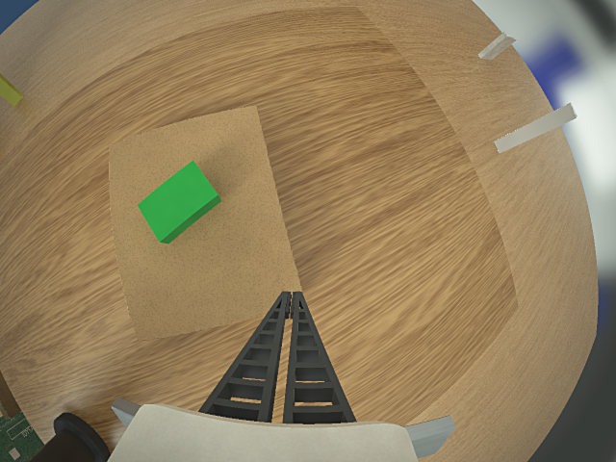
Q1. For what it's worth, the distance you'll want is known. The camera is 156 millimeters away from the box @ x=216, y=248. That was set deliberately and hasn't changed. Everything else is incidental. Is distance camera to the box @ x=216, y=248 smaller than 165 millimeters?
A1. Yes.

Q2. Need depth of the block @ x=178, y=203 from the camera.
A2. Approx. 138 millimeters.

